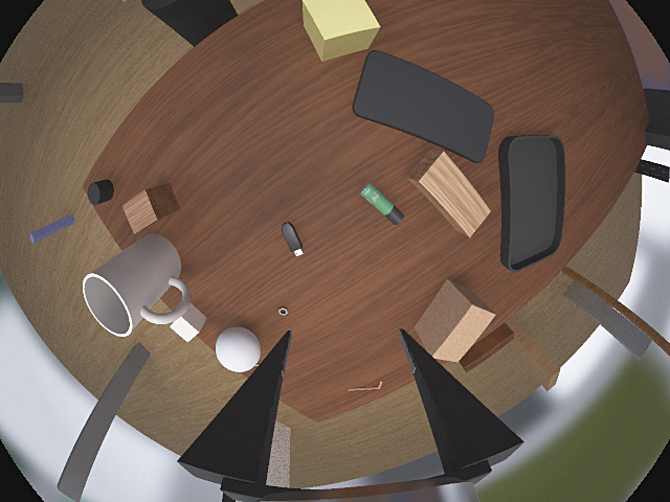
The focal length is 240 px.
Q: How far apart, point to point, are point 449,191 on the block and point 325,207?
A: Approximately 12.4 centimetres
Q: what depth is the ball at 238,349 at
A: Approximately 23.5 centimetres
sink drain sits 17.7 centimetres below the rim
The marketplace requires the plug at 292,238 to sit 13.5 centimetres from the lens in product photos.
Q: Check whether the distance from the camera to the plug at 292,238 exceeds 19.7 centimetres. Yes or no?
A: Yes
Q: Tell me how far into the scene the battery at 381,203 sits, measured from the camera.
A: Approximately 22.3 centimetres
